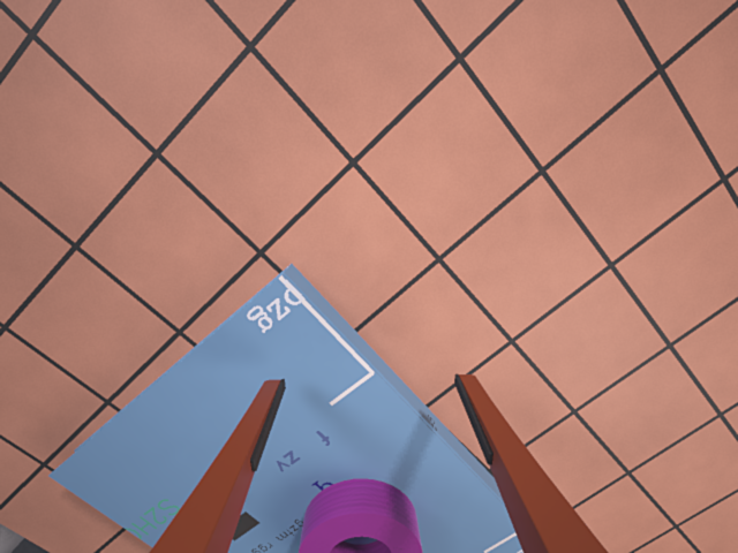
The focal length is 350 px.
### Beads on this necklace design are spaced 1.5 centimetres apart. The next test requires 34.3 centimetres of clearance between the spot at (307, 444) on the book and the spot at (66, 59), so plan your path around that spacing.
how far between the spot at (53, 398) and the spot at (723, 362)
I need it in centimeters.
35.4 centimetres.

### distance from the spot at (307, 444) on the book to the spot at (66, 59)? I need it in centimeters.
19.5 centimetres.

